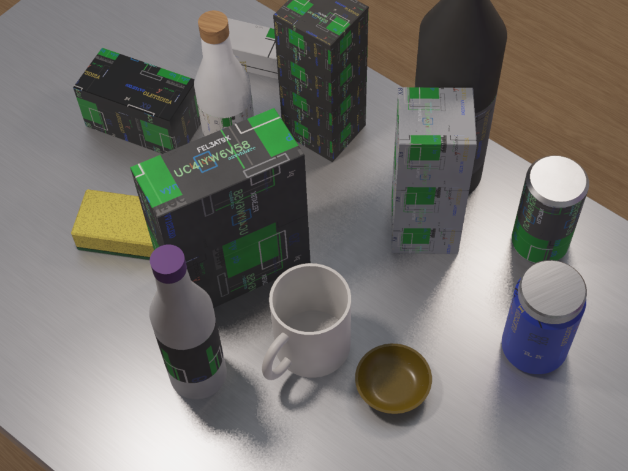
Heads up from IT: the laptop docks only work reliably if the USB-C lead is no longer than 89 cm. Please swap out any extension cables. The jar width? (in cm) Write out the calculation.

Distance from the camera ≈ 106.1 cm
Edges: (510, 307), (577, 326)
Size in pixels = √((577 − 510)² + (326 − 307)²) = 70 px
Focal length ≈ 1080 px
Physical size = distance from the camera × size in pixels ÷ focal length = 106.1 × 70 ÷ 1080 = 6.9 cm
